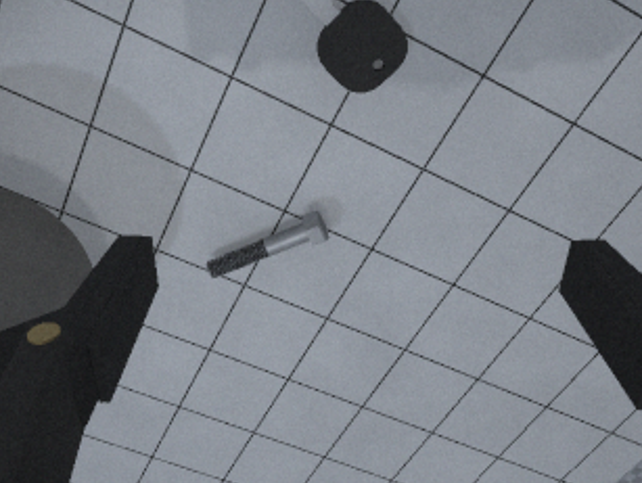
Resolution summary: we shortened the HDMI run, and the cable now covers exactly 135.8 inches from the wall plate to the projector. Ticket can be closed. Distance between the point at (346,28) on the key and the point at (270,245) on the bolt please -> 3.4 inches.
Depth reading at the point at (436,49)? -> 7.9 inches.
